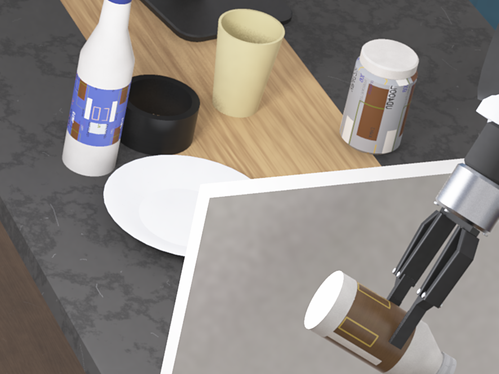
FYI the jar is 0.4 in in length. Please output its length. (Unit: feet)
That 0.4 in doesn't fit this picture. I'd estimate 0.4 ft.
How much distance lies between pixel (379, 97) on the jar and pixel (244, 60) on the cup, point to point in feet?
Approx. 0.5 ft
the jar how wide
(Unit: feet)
Approx. 0.2 ft
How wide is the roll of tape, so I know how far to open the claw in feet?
Approx. 0.3 ft
